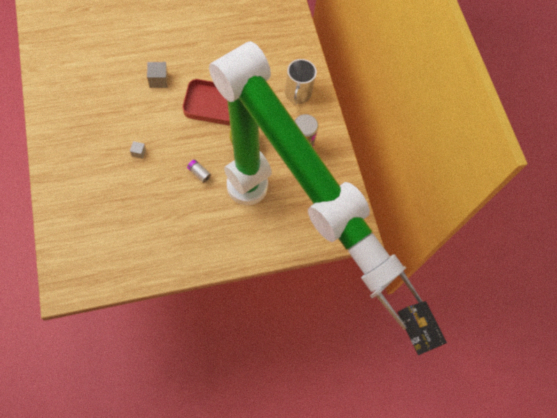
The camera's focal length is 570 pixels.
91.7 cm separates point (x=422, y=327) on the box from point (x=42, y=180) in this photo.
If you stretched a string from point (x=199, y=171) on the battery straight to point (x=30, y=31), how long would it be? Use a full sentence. As the crow flies, point (x=199, y=171) on the battery to point (x=30, y=31) is 61.3 cm.
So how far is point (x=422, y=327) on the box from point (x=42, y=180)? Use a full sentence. Point (x=422, y=327) on the box and point (x=42, y=180) are 91.7 cm apart.
